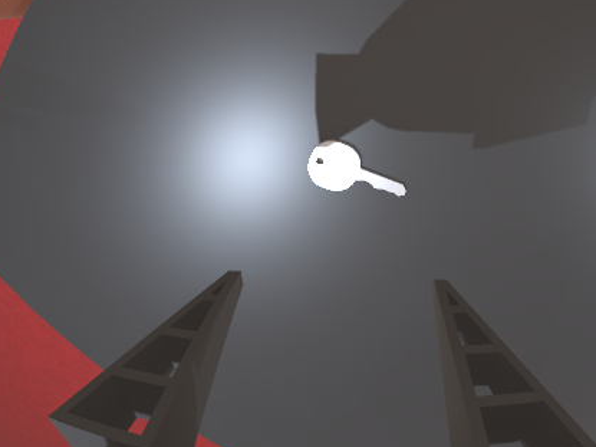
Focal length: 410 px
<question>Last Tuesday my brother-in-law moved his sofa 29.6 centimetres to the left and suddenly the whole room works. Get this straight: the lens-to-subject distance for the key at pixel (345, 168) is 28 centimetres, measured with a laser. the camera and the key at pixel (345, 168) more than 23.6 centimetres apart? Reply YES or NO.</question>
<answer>YES</answer>
